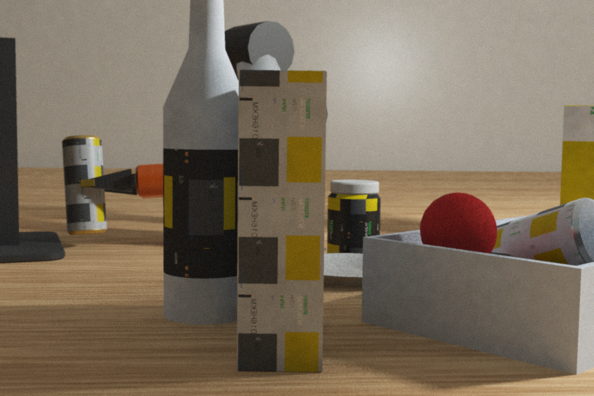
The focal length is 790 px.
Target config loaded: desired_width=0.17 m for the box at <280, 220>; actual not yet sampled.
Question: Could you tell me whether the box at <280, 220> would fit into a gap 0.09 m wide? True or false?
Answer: true

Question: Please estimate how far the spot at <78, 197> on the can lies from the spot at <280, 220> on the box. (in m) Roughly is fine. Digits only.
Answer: 0.6

